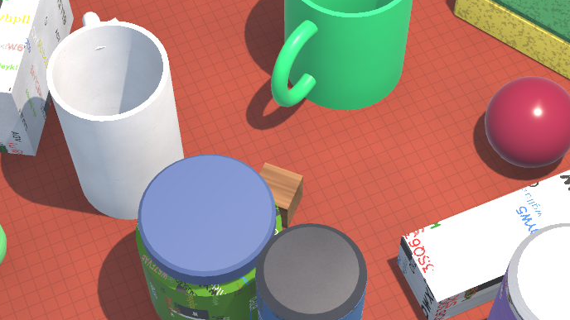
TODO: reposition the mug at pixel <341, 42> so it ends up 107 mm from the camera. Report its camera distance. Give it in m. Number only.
0.668
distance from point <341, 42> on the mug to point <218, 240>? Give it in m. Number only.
0.159
